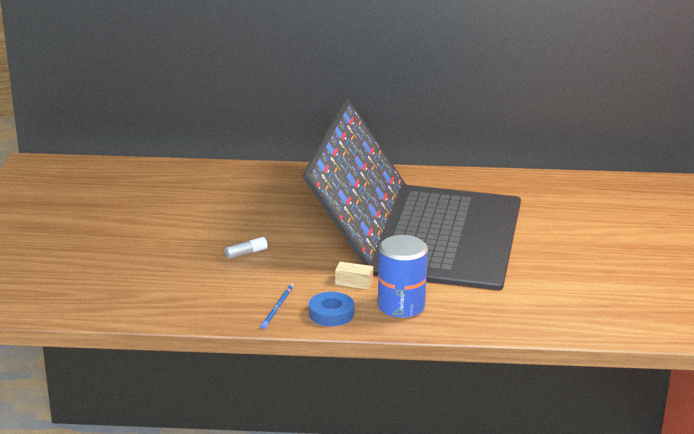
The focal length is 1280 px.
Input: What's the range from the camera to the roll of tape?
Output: about 6.3 feet
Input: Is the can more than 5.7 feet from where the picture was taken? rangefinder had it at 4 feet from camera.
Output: no
